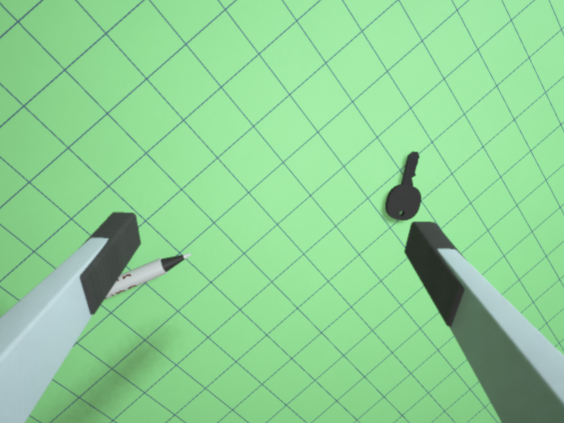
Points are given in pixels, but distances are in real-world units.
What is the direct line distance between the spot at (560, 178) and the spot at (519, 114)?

They're about 6.6 cm apart.

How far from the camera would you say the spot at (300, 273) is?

About 23 cm from the camera.

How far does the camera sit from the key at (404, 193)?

About 22.8 cm from the camera.

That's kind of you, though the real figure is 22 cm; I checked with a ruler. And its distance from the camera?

22 cm, as you mentioned.

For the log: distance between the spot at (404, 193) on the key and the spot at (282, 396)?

16.8 cm

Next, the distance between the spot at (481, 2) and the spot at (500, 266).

I get 18.3 cm.

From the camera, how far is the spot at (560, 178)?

The camera is 24.9 cm from the spot at (560, 178).

